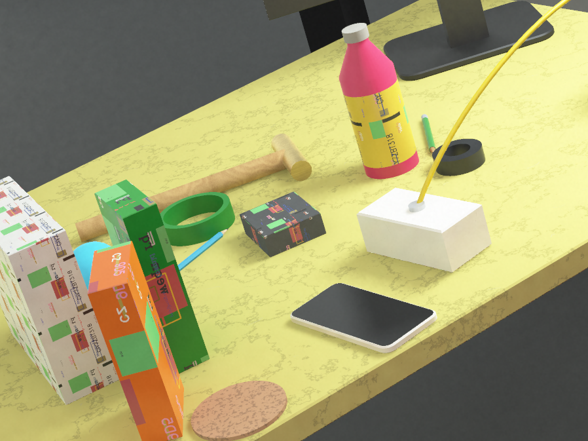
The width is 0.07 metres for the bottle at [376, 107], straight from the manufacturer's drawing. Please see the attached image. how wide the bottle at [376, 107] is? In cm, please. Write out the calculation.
Actual span: about 7.0 cm, as given
So the width is 7.0 cm.
